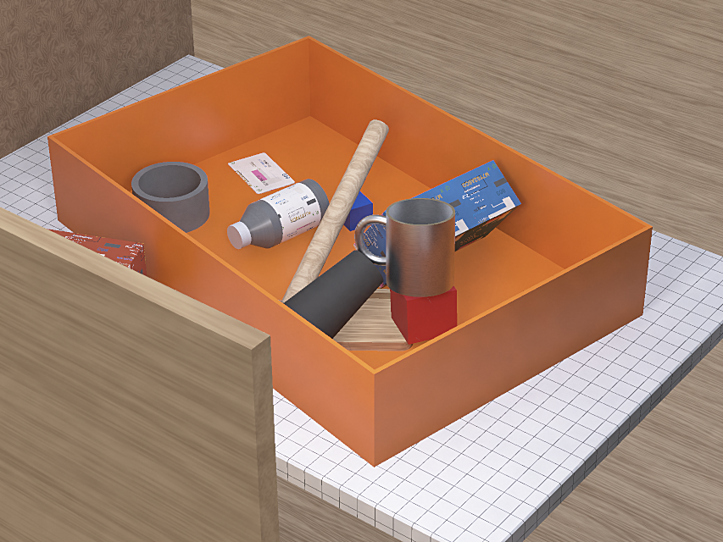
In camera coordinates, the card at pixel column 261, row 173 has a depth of 2.19 meters.
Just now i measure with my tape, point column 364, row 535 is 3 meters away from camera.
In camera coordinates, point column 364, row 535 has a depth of 3 meters.
